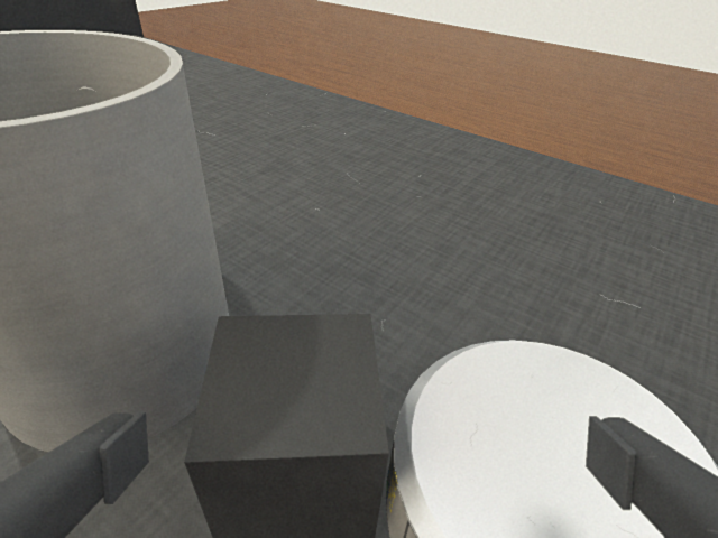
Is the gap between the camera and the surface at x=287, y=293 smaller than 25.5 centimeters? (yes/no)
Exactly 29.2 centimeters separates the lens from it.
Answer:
No
